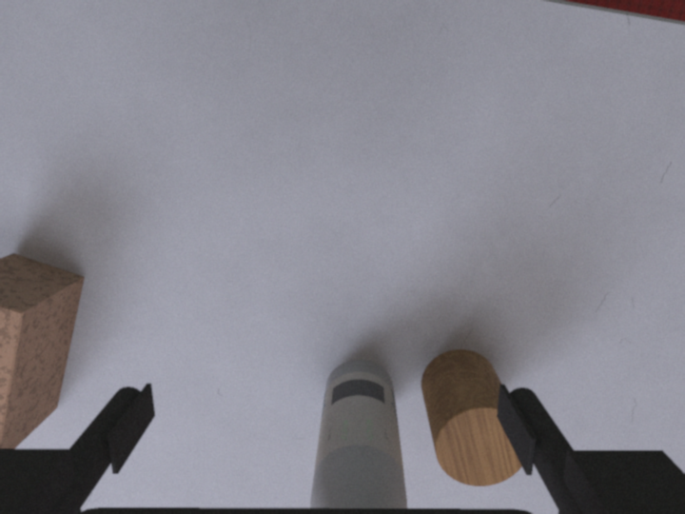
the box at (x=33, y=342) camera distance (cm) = 25.5
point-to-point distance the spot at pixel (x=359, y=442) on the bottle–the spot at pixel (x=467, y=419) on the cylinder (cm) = 5.5
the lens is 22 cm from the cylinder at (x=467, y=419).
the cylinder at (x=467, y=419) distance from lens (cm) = 22
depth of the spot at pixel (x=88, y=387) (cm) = 28.9
